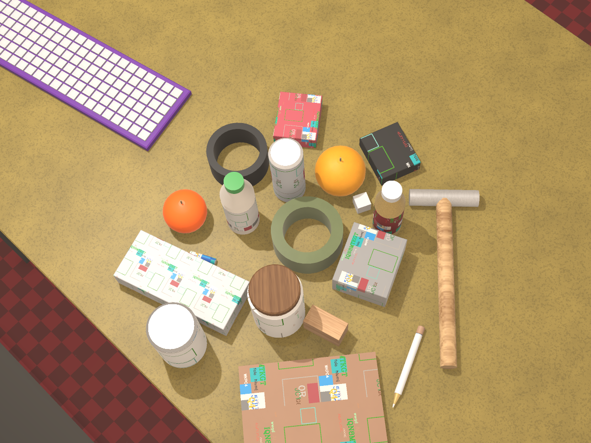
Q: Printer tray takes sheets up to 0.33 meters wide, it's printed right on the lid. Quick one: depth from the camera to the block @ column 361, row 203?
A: 1.38 meters or so.
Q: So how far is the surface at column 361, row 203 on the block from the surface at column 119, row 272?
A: Close to 0.4 meters.
